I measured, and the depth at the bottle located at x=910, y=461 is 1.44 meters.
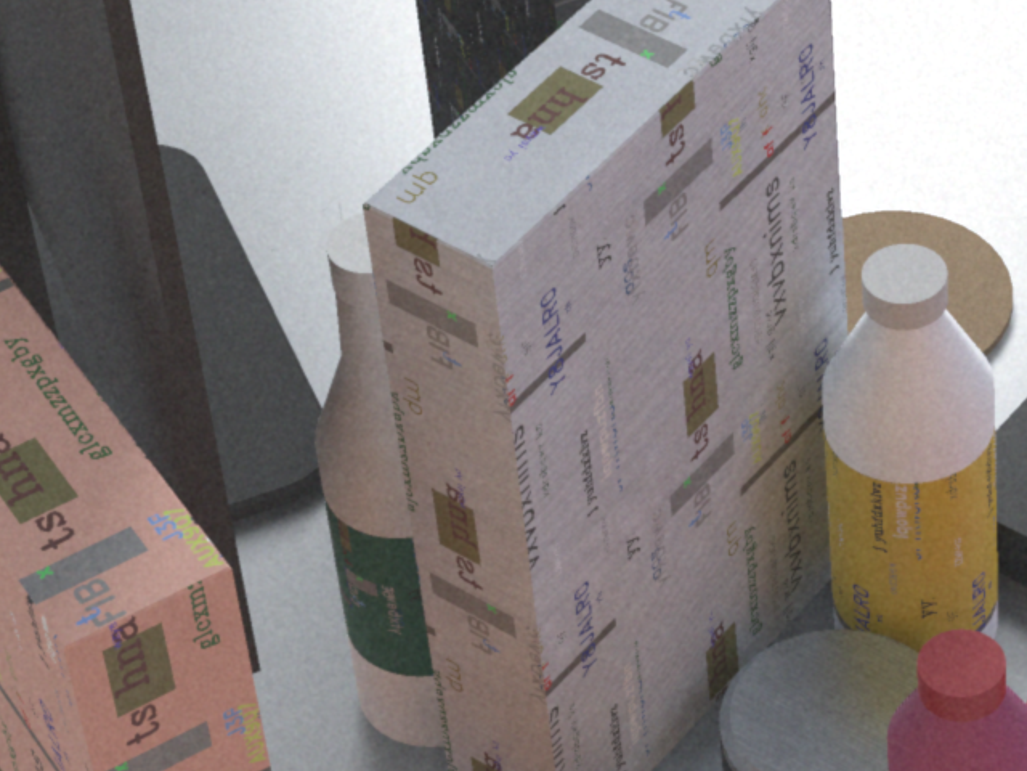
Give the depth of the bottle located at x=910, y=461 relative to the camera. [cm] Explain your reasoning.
Depth ≈ 144.0 cm (your figure)
No estimate is needed, so the answer is 144.0 cm.
